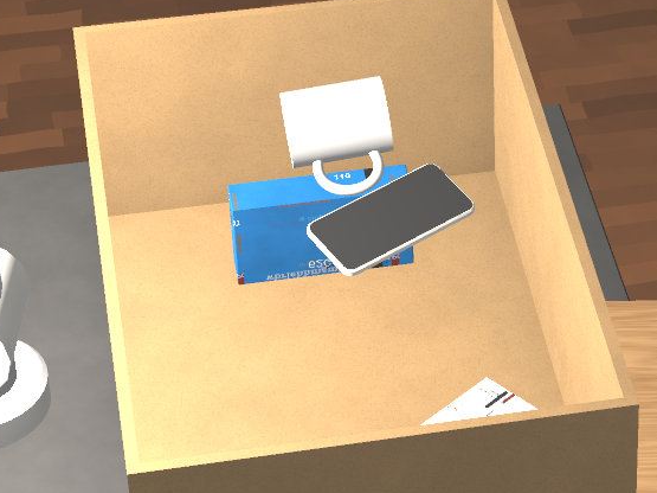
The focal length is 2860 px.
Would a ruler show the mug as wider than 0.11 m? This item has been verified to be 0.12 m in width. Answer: Yes.
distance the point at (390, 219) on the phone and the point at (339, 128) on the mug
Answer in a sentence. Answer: Measured in 3D, the distance from the point at (390, 219) on the phone to the point at (339, 128) on the mug is 0.12 m.
